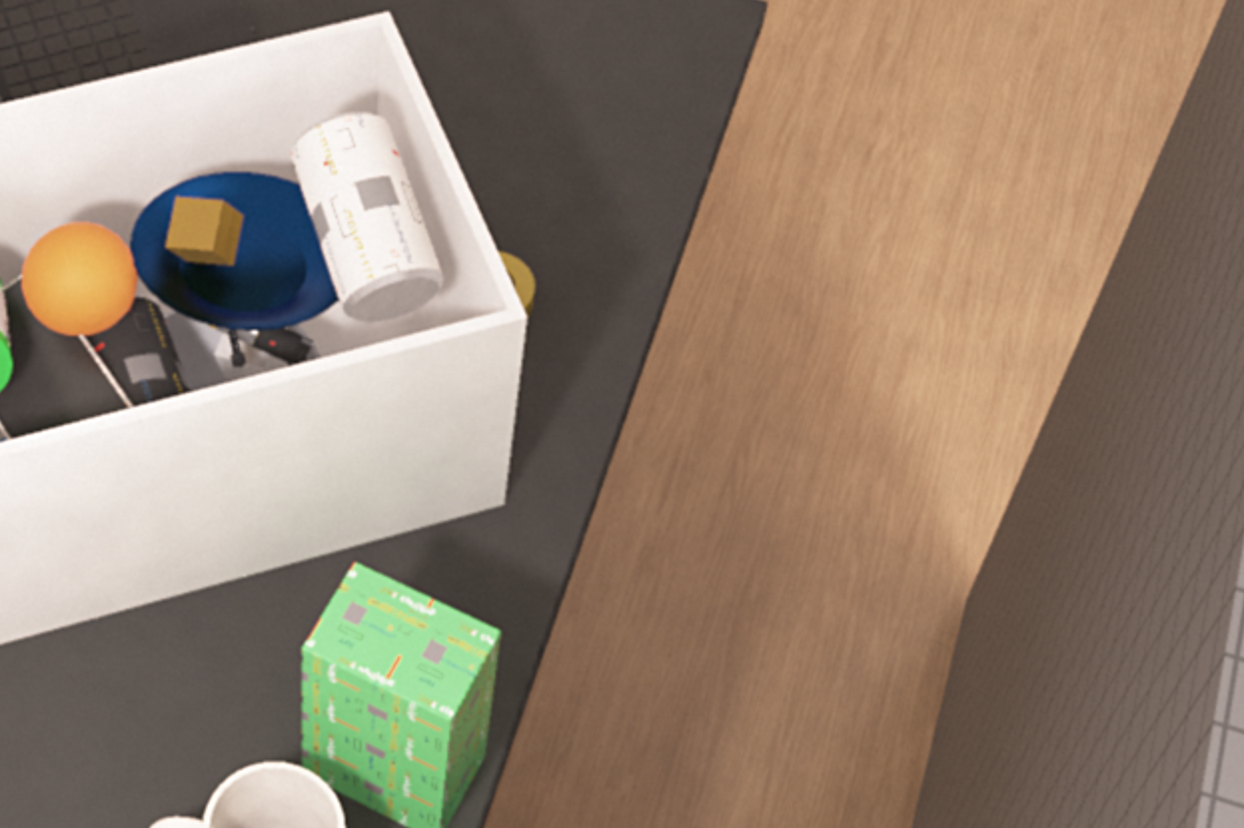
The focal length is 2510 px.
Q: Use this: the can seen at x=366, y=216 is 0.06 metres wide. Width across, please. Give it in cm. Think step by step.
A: Actual size = 6.0 cm (given)
So the width is 6.0 cm.
